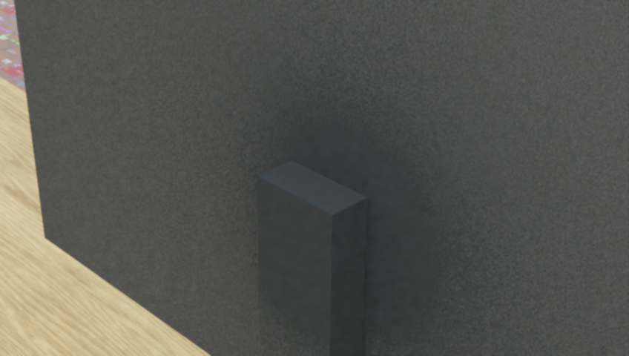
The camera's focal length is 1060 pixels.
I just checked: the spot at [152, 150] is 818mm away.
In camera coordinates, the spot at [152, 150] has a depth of 818mm.
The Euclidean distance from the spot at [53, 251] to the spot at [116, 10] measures 513mm.
